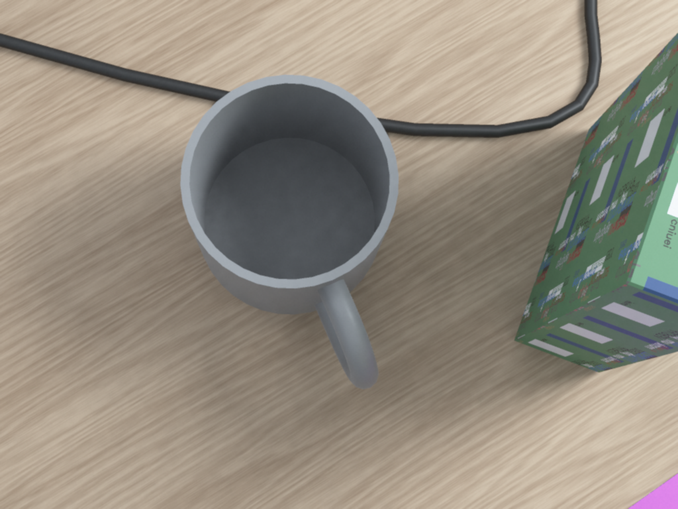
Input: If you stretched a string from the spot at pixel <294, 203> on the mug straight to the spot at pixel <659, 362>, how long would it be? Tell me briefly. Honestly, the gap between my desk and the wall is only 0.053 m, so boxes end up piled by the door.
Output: It's about 0.157 m.
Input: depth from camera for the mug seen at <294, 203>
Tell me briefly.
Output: It's about 0.505 m away.
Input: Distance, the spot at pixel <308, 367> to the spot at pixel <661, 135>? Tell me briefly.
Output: Approximately 0.188 m.
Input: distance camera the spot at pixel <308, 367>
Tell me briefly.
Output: Looks like 0.499 m.
